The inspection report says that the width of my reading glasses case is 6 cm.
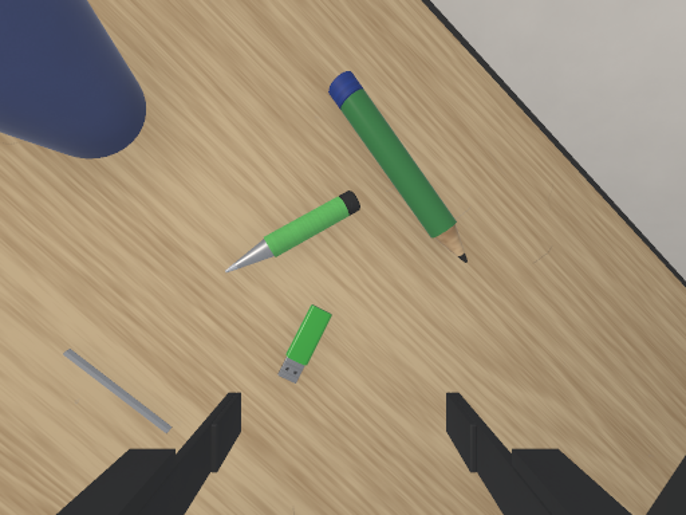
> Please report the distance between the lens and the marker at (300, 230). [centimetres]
17.4
